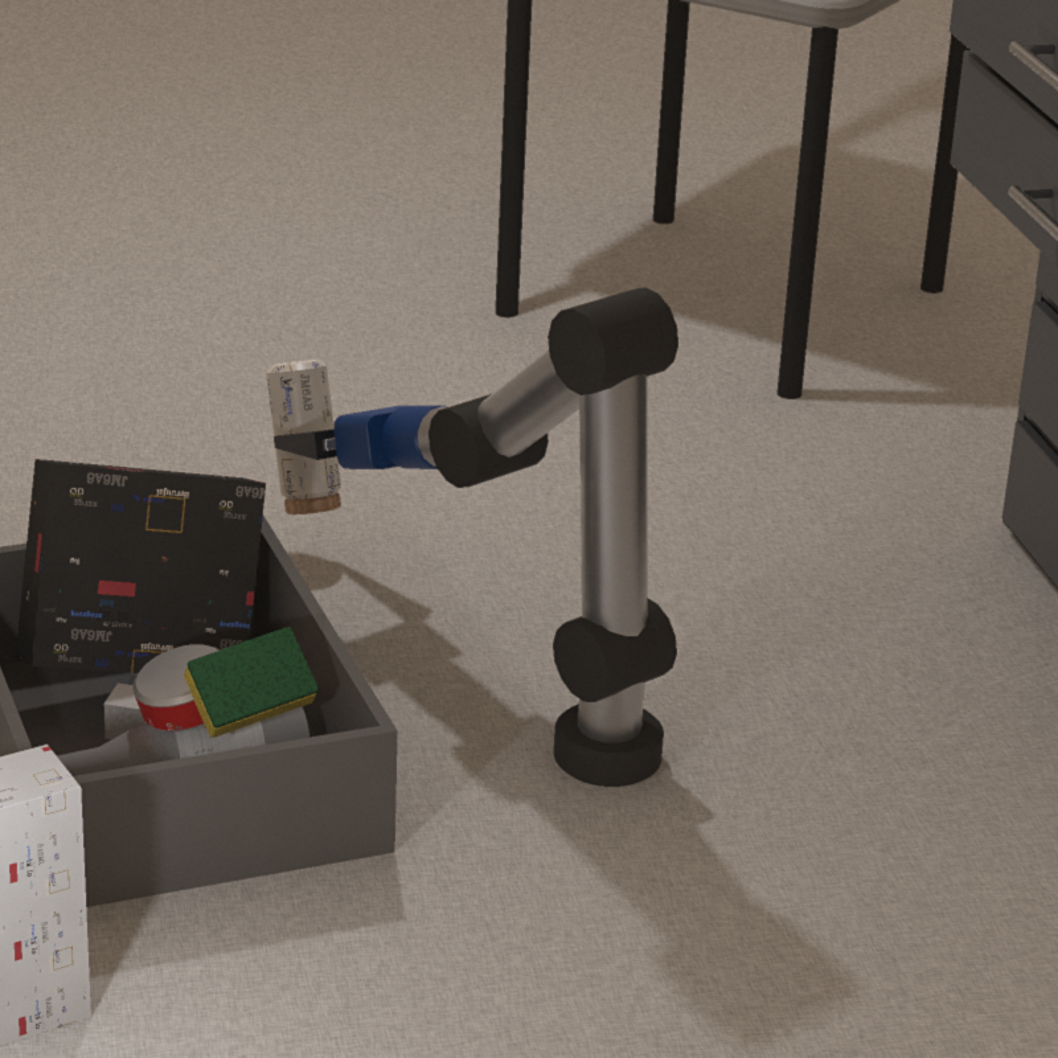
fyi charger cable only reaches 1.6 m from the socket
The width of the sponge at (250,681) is 0.07 m.
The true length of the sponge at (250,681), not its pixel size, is 0.1 m.
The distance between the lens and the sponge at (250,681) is 2.21 m.
